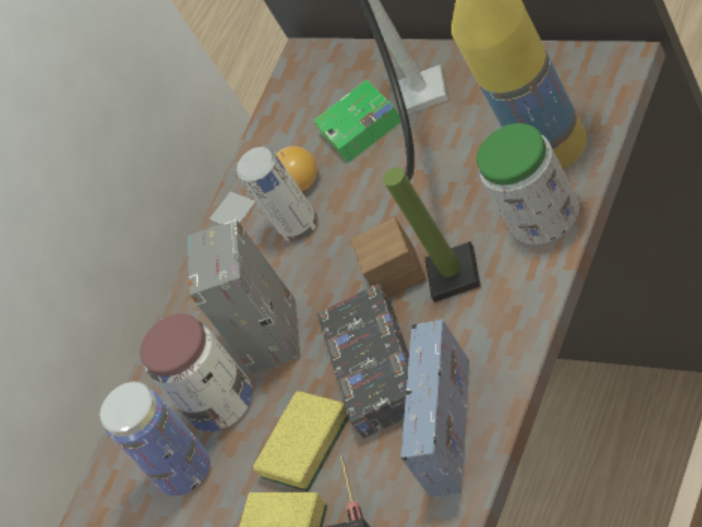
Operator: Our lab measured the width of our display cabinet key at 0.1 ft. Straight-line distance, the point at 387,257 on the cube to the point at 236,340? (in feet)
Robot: 0.7 ft
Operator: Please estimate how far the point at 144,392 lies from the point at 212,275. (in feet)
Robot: 0.5 ft
